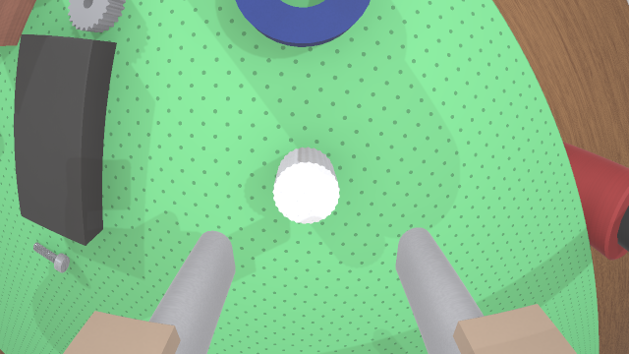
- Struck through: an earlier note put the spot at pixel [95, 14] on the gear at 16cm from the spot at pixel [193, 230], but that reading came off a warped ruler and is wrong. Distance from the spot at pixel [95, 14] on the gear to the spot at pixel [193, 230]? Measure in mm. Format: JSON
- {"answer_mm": 143}
